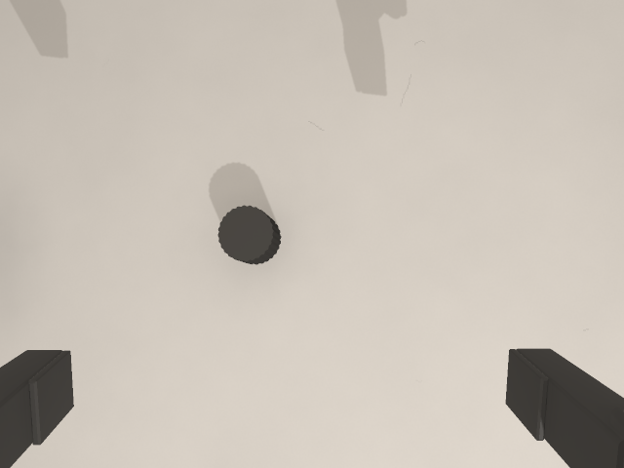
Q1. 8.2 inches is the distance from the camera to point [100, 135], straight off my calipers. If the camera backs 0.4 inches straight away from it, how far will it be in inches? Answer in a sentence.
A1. That comes to 8.6 inches.

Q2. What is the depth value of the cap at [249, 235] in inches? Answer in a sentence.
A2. The camera is 7.1 inches from the cap at [249, 235].

